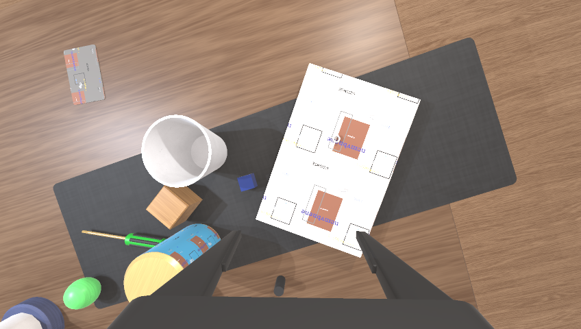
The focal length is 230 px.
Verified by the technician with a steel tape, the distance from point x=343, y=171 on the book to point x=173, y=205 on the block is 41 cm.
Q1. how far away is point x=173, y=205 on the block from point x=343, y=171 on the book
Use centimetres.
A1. 41

